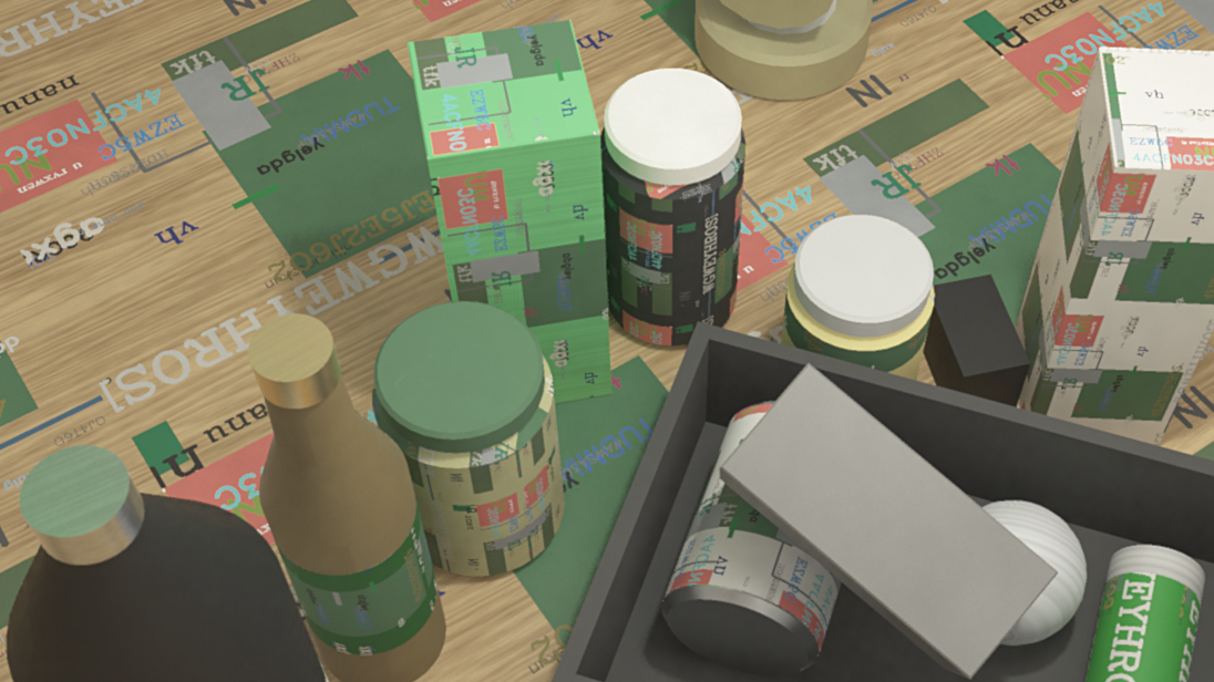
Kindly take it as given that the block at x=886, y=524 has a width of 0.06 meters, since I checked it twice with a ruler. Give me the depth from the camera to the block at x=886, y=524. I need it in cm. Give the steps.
Real span = 6.0 cm (as stated)
Edge pixels: (839, 579), (933, 467)
Span in the image = sqrt((933 - 839)^2 + (579 - 467)^2) = 146 px
Focal length: about 1640 px
Depth = focal length * real span / span in the image = 1640 * 6.0 / 146 = 67.4 cm
